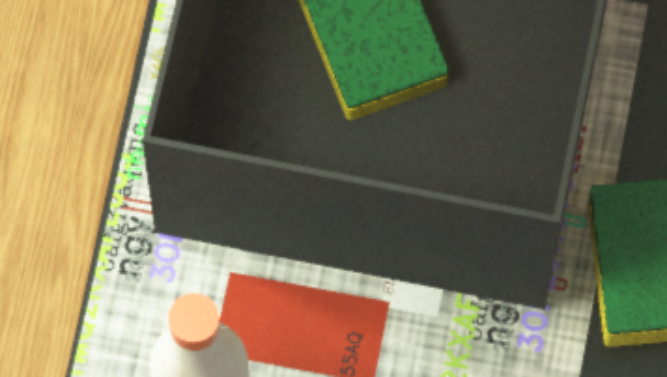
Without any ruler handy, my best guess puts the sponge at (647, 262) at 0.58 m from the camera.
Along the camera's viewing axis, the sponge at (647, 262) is 2.43 m out.
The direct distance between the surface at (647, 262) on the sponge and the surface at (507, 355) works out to 0.11 m.
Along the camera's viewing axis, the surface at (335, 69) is 2.48 m out.
